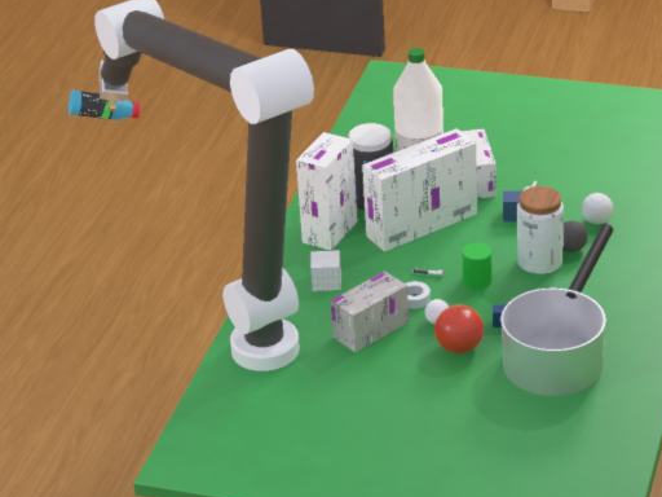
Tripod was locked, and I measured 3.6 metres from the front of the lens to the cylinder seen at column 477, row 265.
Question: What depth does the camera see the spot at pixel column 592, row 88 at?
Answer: ~4.2 metres

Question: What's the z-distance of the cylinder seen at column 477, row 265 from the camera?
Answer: 3.6 metres

